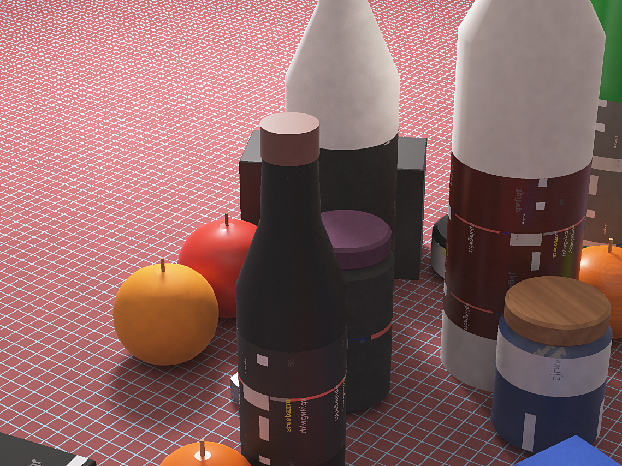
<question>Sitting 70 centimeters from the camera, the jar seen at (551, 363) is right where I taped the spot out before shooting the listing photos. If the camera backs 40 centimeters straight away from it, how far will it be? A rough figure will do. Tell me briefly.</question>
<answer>That would be 110 centimeters.</answer>
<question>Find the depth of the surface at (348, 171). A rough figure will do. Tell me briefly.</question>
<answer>The surface at (348, 171) is at a depth of 79 centimeters.</answer>
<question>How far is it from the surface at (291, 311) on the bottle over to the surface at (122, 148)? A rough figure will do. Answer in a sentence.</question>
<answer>As the crow flies, the surface at (291, 311) on the bottle to the surface at (122, 148) is 59 centimeters.</answer>
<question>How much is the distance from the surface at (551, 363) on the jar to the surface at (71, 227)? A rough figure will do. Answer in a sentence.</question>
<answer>Measured in 3D, the distance from the surface at (551, 363) on the jar to the surface at (71, 227) is 47 centimeters.</answer>
